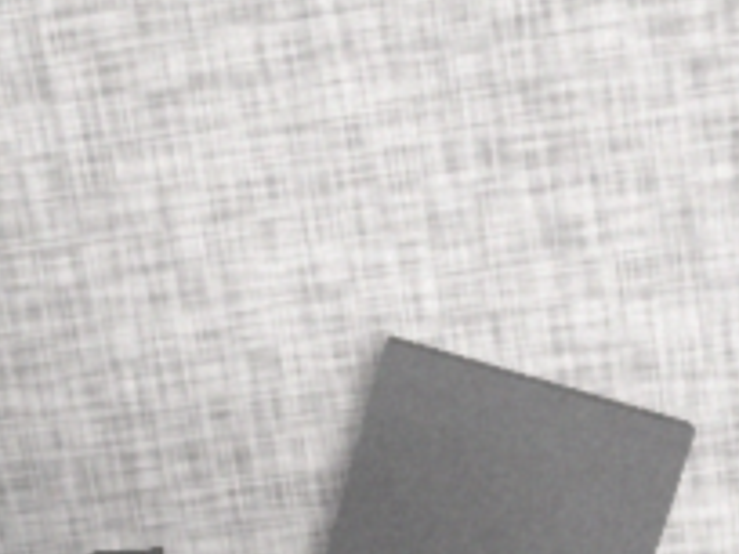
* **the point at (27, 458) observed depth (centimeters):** 27
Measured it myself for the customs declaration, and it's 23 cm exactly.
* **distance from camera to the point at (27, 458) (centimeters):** 23
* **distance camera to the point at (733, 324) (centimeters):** 22
